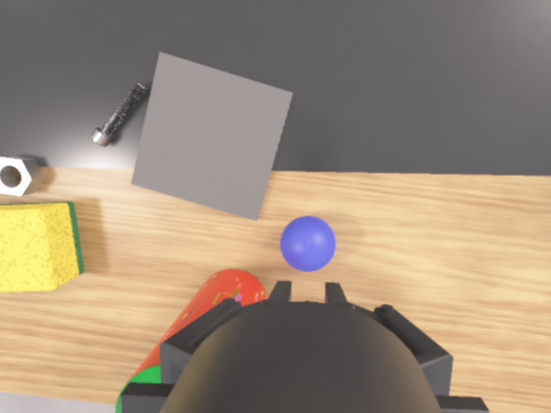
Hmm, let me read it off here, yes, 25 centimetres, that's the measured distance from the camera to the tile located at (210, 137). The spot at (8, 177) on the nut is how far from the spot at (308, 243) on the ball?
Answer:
20.6 centimetres
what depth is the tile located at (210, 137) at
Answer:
25 centimetres
